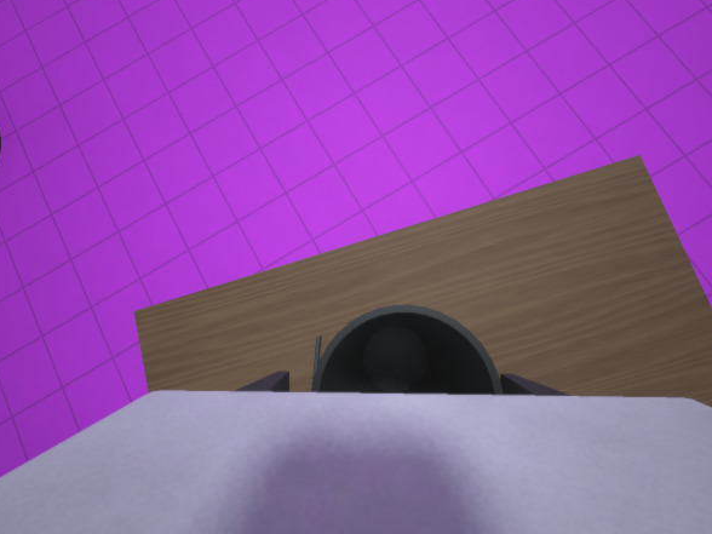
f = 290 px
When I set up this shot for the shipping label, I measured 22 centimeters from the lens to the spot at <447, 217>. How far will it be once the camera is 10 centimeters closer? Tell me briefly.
That would be 12 centimeters.
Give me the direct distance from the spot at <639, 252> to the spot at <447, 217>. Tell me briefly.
Straight line: 13.7 centimeters.
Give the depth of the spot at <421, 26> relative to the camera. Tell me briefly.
Depth: 24.6 centimeters.
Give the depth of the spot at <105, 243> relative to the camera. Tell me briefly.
It's 24.4 centimeters away.
